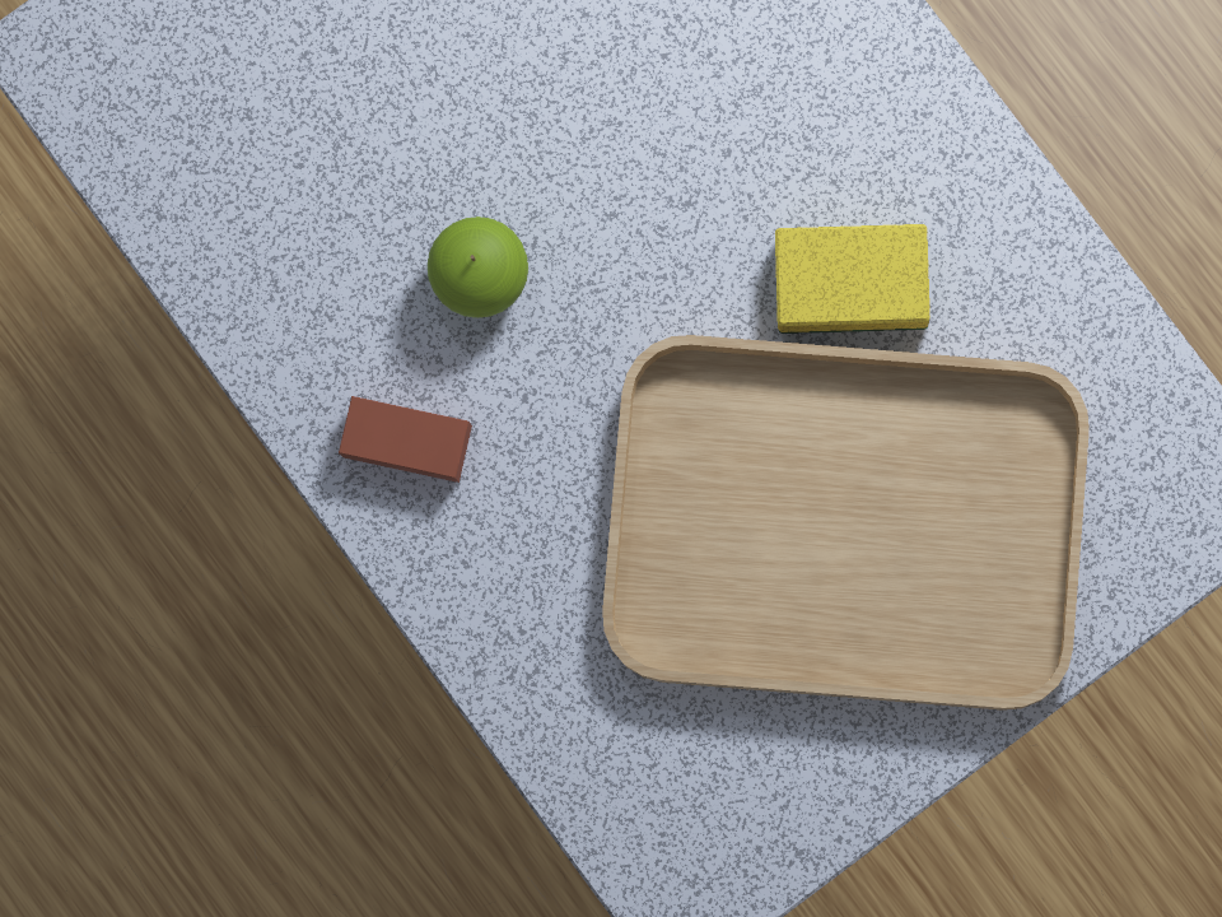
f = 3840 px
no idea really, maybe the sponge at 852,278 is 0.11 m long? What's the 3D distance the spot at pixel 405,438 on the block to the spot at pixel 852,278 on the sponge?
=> 0.31 m or so.
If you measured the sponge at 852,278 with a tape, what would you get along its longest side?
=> Estimated 0.1 m.
